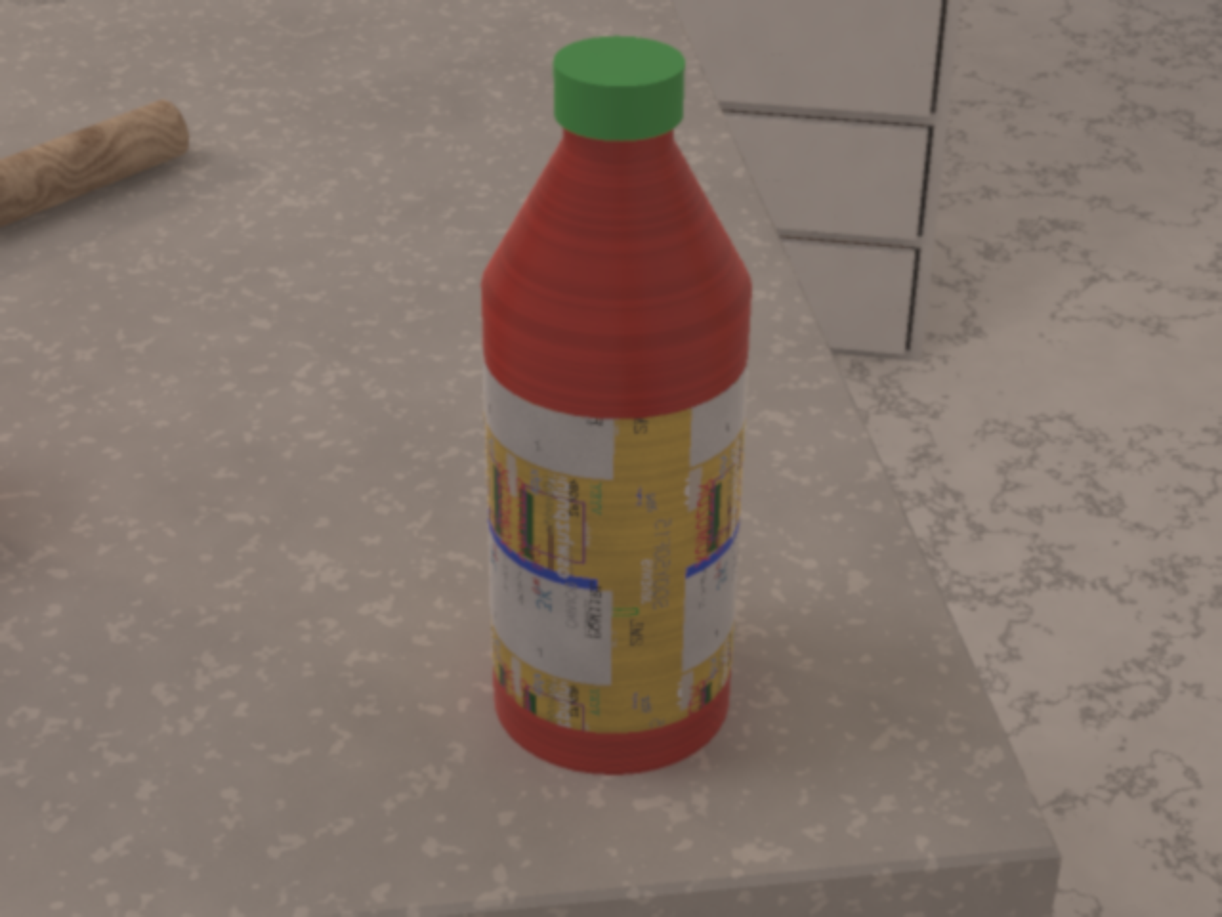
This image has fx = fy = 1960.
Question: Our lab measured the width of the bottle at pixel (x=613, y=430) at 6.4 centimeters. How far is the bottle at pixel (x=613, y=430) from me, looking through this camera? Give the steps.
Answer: Real size ≈ 6.4 cm (your figure)
Endpoints: (484, 405), (745, 405)
Size in the image = 745 − 484 = 261 px
Depth = focal length × real size ÷ size in the image = 1960 × 6.4 ÷ 261 = 48.1 cm
